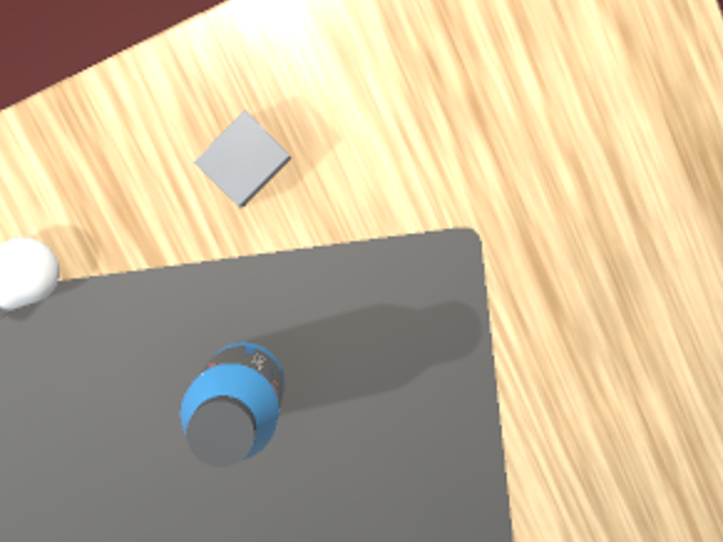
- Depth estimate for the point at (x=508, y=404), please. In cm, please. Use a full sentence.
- In camera coordinates, the point at (x=508, y=404) has a depth of 53.4 cm.
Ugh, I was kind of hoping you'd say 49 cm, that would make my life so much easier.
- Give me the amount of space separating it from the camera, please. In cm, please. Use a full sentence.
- The camera is separated from the point at (x=508, y=404) by 53.4 cm.
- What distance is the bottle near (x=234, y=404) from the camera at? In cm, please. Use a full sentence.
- The distance from the camera to the bottle near (x=234, y=404) is 40.3 cm.
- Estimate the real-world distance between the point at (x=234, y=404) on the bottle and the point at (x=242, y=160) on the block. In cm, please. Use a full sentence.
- The direct distance between the point at (x=234, y=404) on the bottle and the point at (x=242, y=160) on the block works out to 14.3 cm.
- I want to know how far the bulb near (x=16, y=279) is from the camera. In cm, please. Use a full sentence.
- In camera coordinates, the bulb near (x=16, y=279) has a depth of 48.3 cm.
